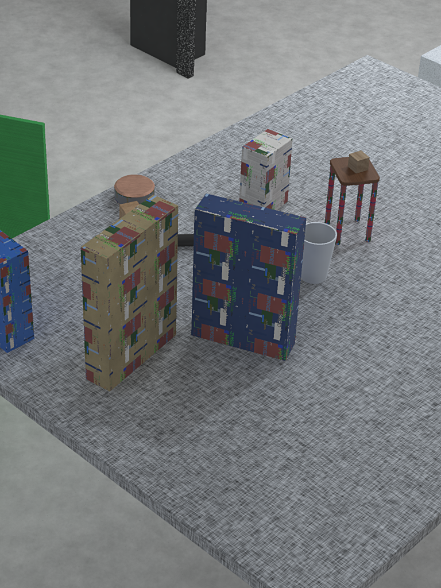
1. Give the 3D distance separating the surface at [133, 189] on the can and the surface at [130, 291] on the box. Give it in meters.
About 0.56 metres, straight-line.
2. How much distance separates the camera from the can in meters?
The depth is 2.72 metres.
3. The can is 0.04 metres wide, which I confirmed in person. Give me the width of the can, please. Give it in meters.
0.04 metres
